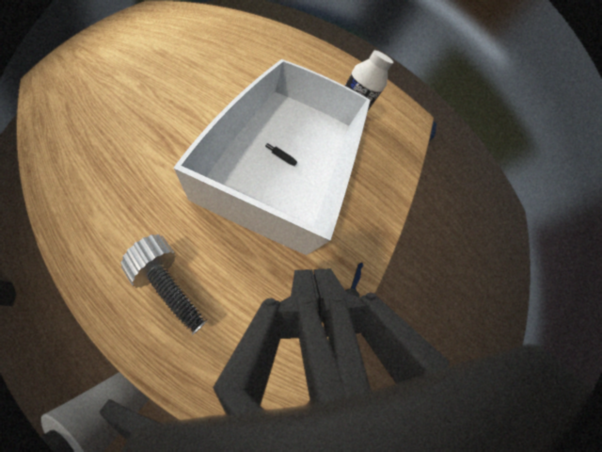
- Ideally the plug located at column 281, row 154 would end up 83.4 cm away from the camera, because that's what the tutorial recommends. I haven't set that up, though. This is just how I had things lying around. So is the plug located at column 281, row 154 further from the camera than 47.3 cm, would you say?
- no
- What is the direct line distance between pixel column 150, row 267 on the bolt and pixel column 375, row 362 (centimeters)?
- approx. 139 cm
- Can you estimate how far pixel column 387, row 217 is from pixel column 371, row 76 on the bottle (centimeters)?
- approx. 19 cm
